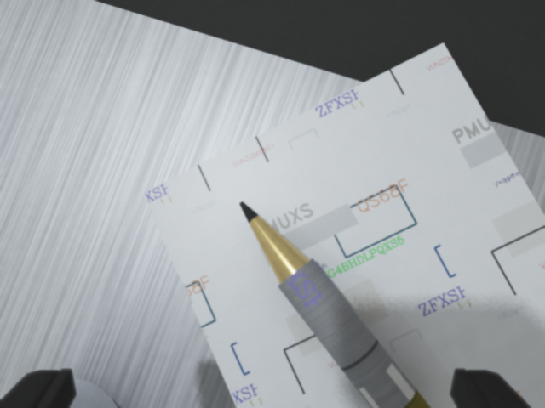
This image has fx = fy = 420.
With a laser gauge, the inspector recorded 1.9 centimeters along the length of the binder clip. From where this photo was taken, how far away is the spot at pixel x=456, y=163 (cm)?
14.5 centimeters.

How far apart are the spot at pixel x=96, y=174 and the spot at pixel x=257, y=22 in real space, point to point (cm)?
9.1 centimeters.

